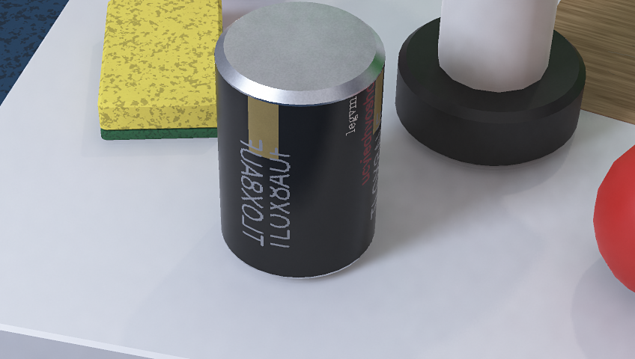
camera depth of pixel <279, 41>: 602 millimetres
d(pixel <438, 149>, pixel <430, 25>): 74 millimetres
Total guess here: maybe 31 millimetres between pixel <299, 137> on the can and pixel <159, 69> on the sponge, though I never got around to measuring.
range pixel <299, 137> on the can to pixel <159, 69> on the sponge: 165 millimetres
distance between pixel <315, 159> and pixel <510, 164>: 147 millimetres
